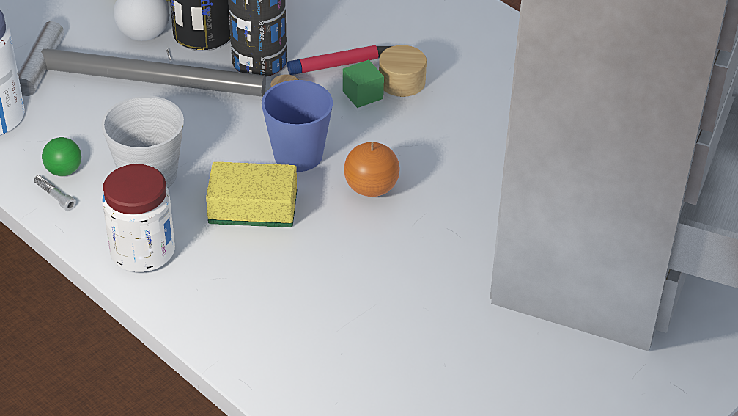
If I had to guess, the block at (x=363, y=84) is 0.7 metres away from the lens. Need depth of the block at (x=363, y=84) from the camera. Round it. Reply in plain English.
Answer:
The distance from the camera to the block at (x=363, y=84) is 1.8 metres.
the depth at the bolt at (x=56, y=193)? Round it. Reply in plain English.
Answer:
The distance from the camera to the bolt at (x=56, y=193) is 1.6 metres.
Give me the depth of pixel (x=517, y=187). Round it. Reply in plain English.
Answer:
Seen from the camera, pixel (x=517, y=187) lies at a depth of 1.4 metres.
